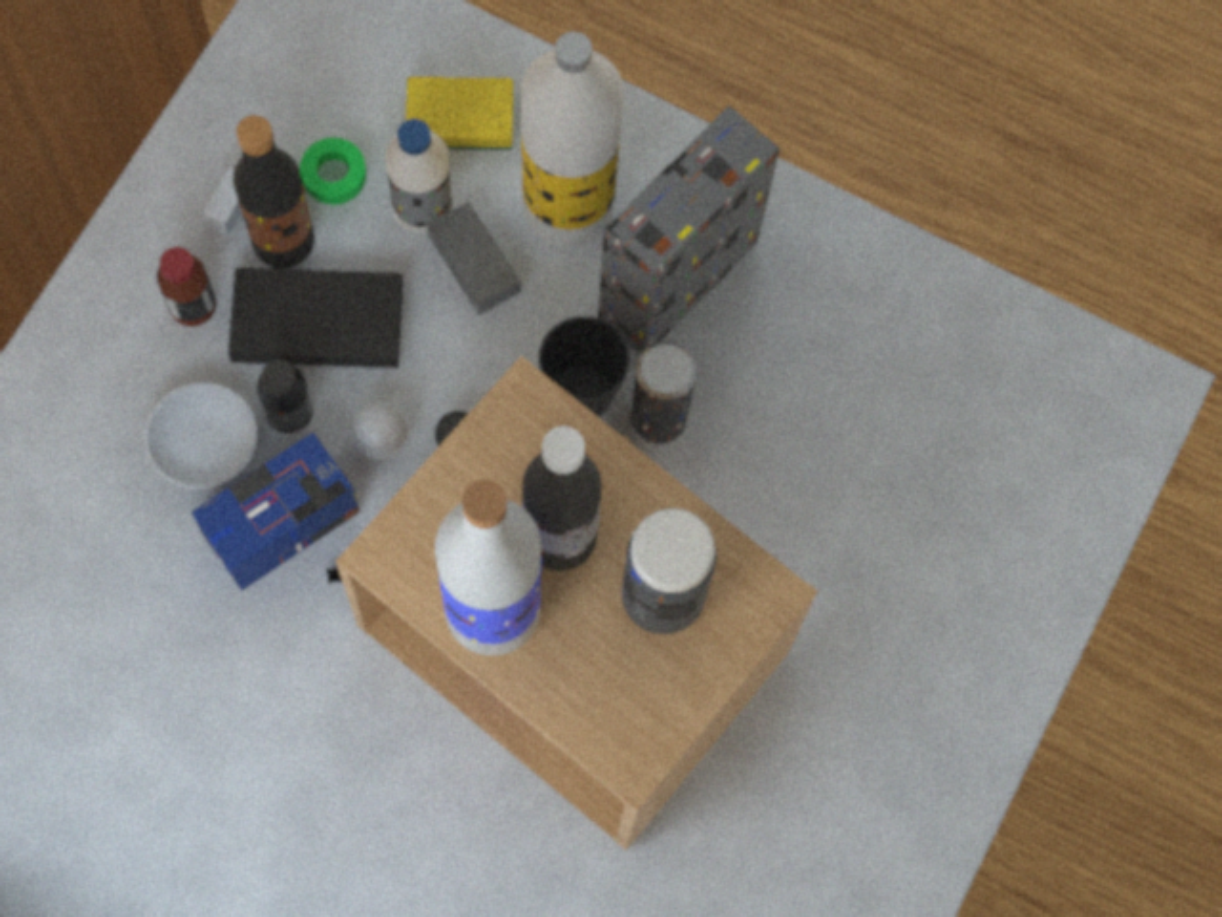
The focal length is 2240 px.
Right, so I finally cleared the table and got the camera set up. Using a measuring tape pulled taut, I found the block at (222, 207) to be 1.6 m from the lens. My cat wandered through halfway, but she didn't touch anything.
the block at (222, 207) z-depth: 1.6 m.
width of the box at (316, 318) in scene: 0.07 m.
